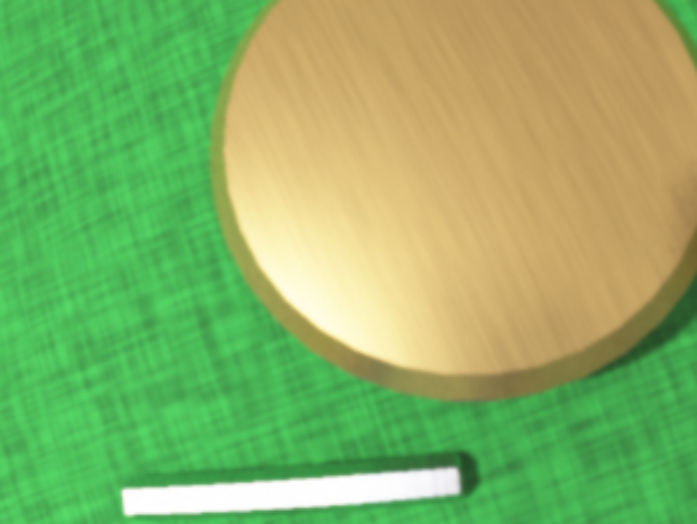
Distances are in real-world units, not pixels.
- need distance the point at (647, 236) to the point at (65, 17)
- 5.7 in
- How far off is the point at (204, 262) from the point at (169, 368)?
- 0.9 in
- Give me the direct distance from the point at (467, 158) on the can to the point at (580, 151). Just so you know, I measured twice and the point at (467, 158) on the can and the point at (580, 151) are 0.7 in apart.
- 0.7 in
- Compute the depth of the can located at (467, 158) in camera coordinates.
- 4.3 in
